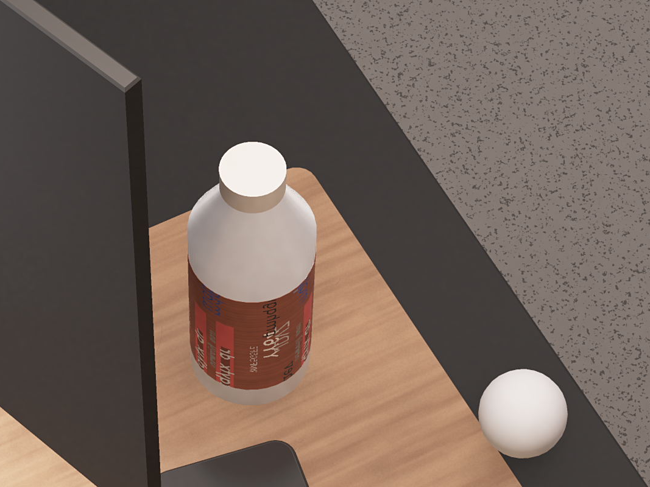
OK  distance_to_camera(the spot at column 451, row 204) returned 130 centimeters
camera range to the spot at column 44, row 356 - 104.6 centimeters.
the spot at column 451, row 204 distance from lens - 130 centimeters.
